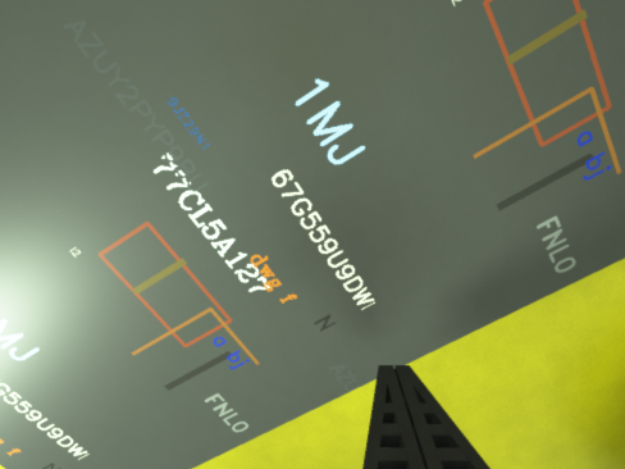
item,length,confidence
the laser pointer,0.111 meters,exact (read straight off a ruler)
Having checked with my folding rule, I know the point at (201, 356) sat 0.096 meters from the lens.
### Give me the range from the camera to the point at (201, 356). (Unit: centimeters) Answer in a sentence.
The depth is 9.6 cm.

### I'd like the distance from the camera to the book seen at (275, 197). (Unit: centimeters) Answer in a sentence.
The camera is 8.1 cm from the book seen at (275, 197).

